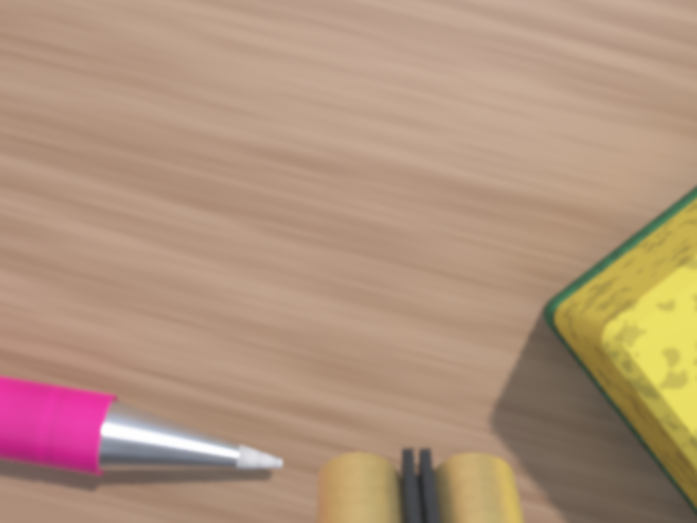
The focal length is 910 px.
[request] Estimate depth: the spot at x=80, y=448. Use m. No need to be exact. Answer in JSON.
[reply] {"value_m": 0.14}
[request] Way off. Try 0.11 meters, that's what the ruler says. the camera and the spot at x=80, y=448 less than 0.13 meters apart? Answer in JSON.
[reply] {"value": true}
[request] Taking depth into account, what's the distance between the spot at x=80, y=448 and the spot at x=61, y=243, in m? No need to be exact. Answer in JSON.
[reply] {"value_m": 0.03}
